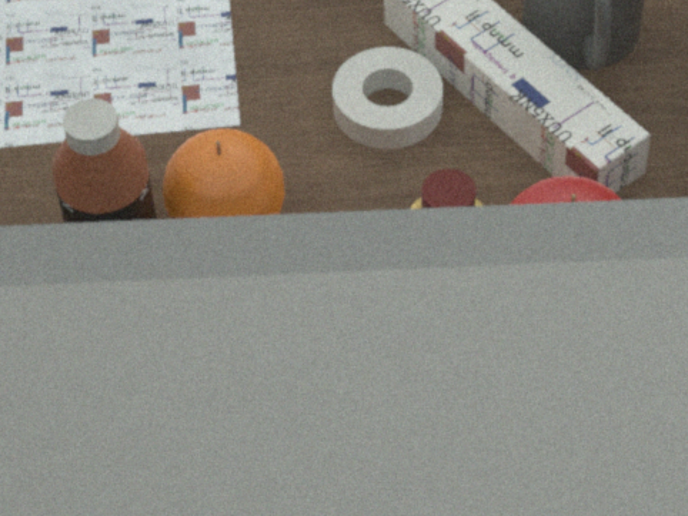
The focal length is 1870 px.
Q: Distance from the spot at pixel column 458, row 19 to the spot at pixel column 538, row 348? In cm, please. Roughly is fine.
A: 68
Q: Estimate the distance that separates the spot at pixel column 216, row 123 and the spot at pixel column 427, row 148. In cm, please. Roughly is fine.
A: 14
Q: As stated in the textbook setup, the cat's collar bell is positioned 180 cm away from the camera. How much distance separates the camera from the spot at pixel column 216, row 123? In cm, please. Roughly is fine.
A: 118
